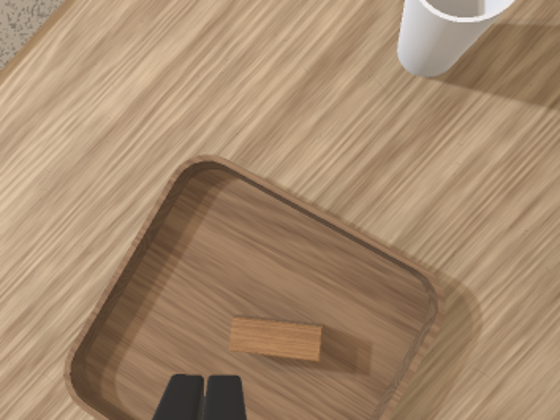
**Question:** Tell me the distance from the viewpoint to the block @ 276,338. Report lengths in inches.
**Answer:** 13

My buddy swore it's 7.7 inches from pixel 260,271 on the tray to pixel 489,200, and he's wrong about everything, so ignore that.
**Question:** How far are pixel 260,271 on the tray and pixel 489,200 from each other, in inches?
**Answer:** 7.3

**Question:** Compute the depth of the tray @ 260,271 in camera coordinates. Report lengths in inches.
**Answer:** 14.7

